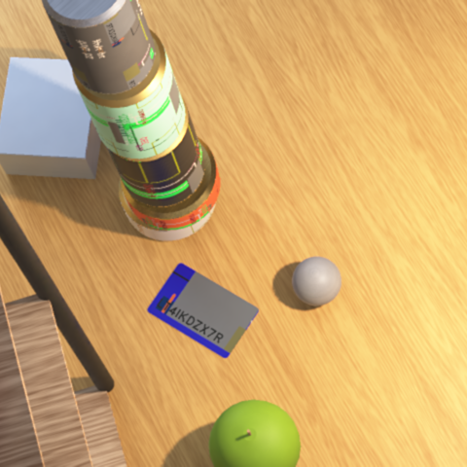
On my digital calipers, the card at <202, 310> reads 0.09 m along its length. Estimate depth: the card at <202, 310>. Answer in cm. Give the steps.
Real size = 9.0 cm (from the question)
Opposite edges: (163, 286), (242, 334)
Size in pixels = sqrt((242 - 163)^2 + (334 - 286)^2) = 92 px
Focal length: about 2020 px
Distance = focal length * real size / size in pixels = 2020 * 9.0 / 92 = 197.6 cm
